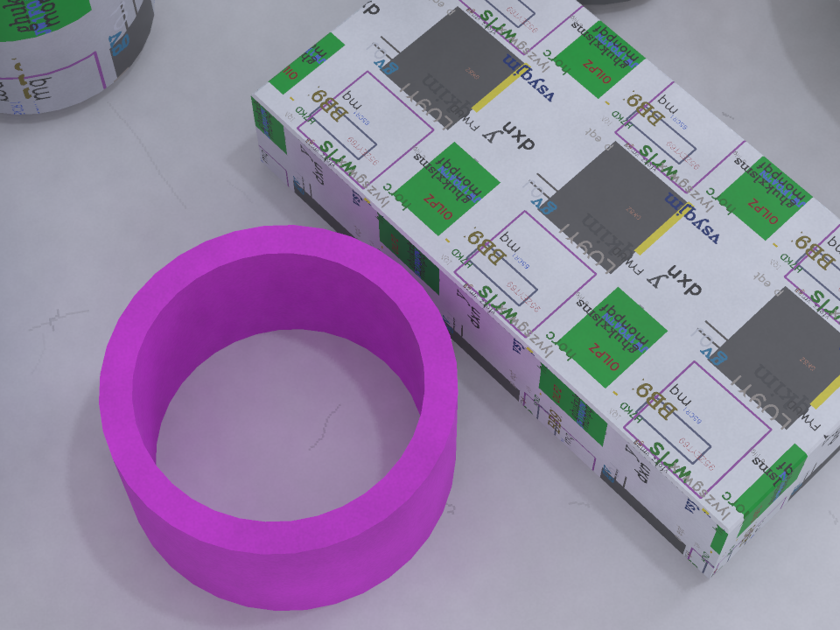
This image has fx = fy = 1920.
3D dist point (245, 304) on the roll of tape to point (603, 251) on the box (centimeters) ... 10.1
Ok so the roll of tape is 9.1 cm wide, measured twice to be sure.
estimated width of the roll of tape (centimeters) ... 9.1
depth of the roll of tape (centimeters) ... 53.7
